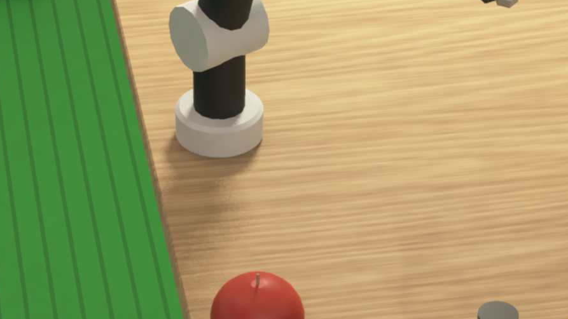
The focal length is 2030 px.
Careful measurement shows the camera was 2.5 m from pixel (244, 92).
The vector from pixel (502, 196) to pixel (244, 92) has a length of 0.34 m.
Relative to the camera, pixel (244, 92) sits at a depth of 2.5 m.
